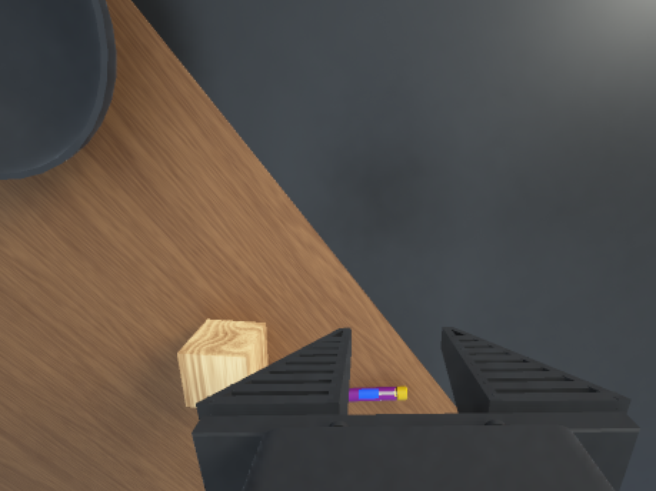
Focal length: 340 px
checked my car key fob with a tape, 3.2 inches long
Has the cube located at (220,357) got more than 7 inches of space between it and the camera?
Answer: yes
